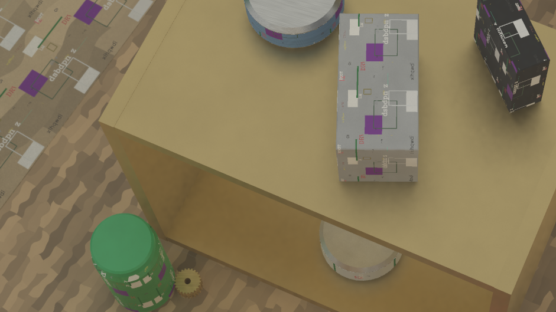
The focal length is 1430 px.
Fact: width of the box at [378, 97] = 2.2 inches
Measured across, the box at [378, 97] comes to 2.2 inches.
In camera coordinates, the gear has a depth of 49.6 inches.
